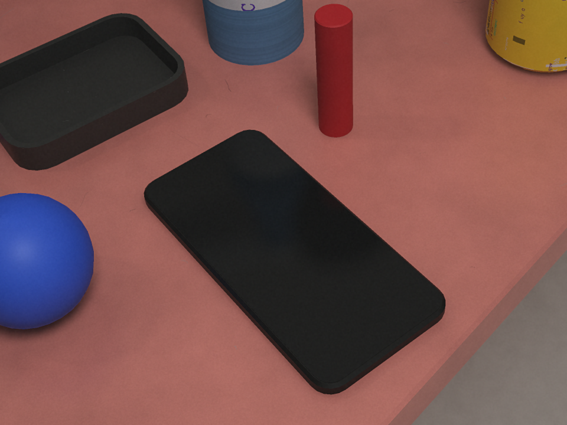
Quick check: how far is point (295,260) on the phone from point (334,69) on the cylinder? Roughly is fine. 10 centimetres
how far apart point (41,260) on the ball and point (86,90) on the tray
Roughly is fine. 17 centimetres
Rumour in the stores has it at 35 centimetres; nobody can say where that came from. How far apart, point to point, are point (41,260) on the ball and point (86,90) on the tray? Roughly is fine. 17 centimetres
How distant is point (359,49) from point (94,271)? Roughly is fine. 21 centimetres
